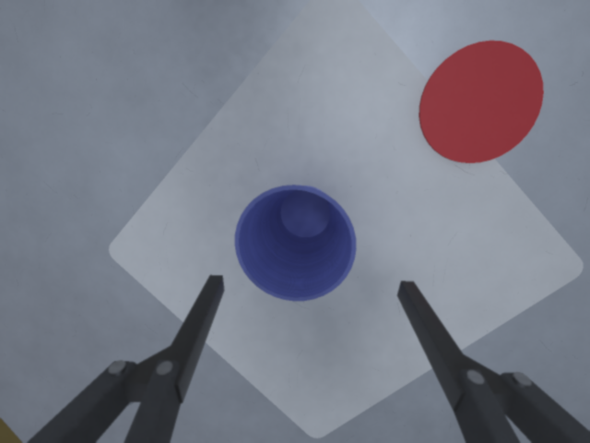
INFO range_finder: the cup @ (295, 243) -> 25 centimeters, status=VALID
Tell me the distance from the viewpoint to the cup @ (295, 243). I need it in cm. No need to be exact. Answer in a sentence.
The camera is separated from the cup @ (295, 243) by 25 centimeters.
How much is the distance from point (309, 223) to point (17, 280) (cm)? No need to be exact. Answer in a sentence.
A straight line from point (309, 223) to point (17, 280) would be 37 centimeters long.
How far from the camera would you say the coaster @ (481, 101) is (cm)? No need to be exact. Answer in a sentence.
The coaster @ (481, 101) is at a depth of 22 centimeters.
